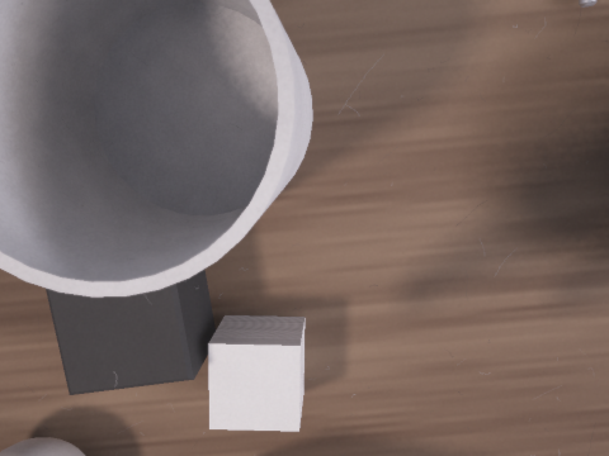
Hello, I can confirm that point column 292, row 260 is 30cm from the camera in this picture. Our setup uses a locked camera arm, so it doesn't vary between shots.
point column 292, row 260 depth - 30cm
